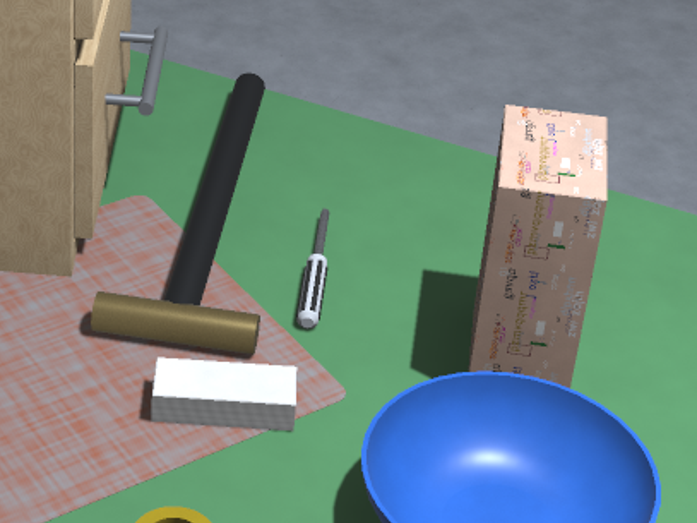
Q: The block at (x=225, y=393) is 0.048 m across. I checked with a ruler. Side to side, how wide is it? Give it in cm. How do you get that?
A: Real span = 4.8 cm (as stated)
No estimate is needed, so the answer is 4.8 cm.
